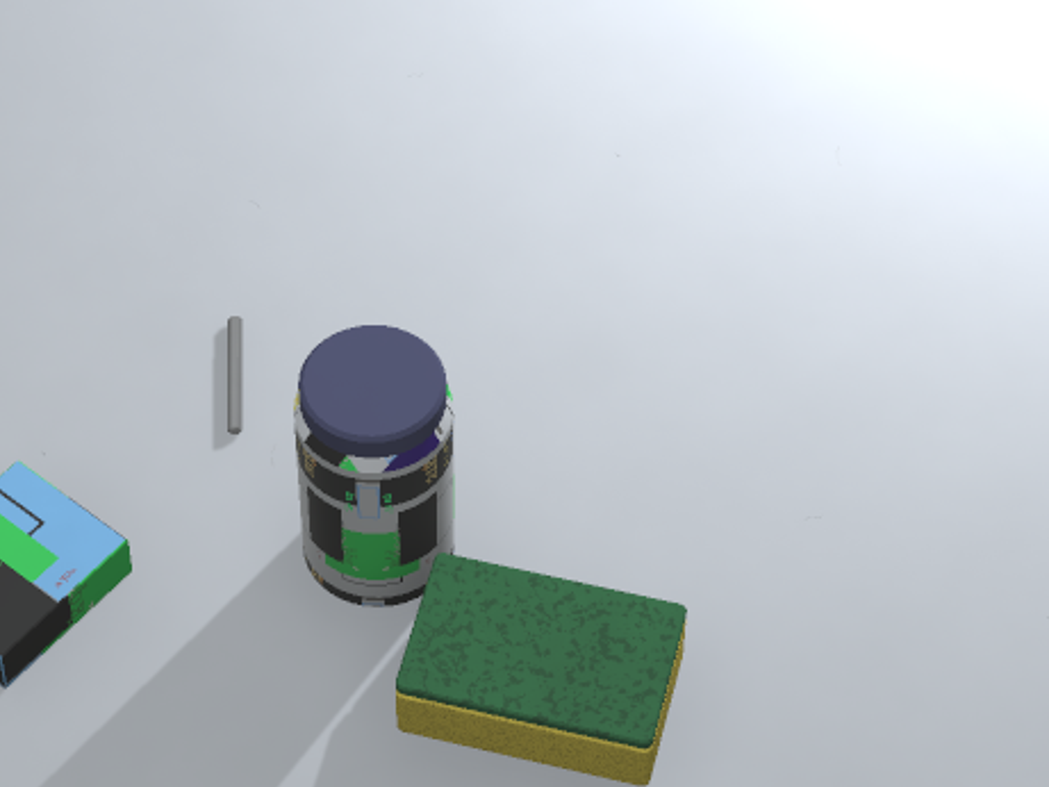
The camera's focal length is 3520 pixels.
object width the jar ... 0.07 m
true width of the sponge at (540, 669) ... 0.08 m
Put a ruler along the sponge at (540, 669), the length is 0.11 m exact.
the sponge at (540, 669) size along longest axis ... 0.11 m
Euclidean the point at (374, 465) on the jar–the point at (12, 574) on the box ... 0.18 m
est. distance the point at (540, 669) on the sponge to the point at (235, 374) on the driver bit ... 0.22 m
